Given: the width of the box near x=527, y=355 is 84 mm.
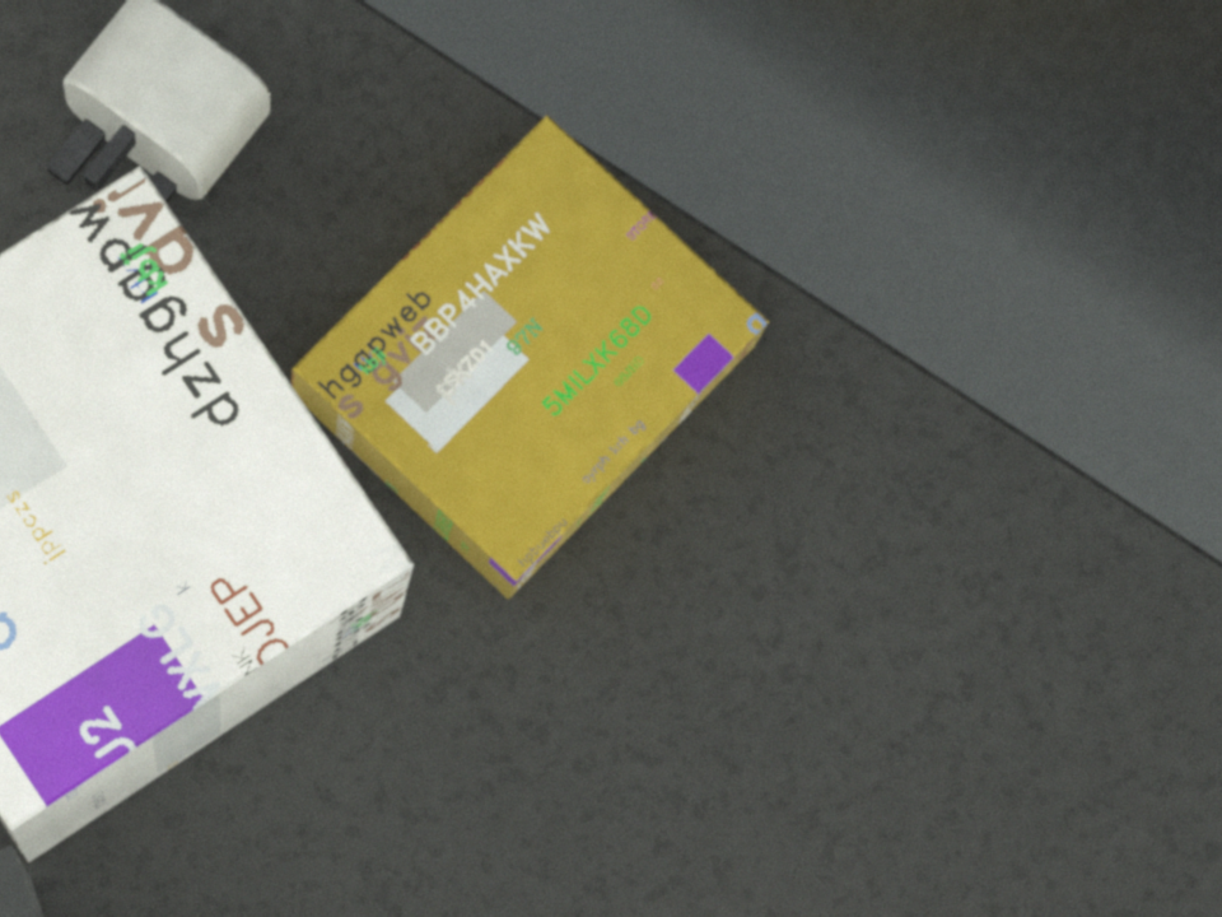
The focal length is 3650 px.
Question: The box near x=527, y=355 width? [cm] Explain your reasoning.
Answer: Actual span ~ 8.4 cm (your figure)
No estimate is needed, so the answer is 8.4 cm.
